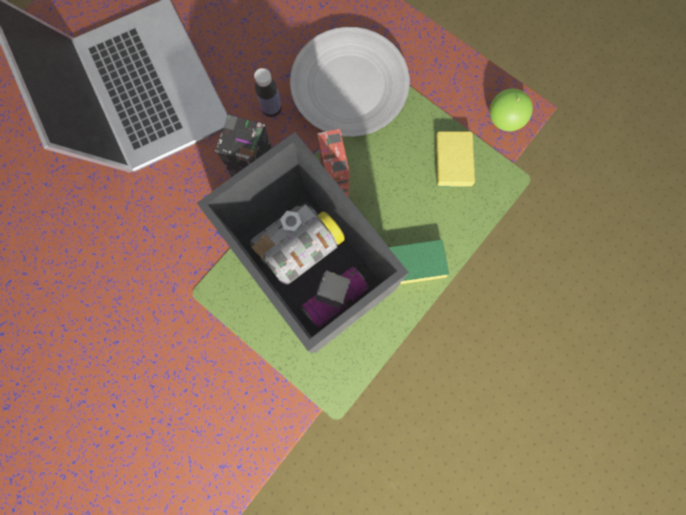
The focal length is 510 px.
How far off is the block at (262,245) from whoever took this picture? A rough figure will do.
Approximately 35 in.
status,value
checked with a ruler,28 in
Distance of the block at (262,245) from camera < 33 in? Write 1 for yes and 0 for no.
1
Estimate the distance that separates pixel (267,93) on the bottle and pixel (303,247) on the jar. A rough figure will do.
11 in
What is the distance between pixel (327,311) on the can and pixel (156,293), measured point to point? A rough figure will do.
I get 11 in.
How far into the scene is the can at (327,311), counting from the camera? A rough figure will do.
Depth: 31 in.
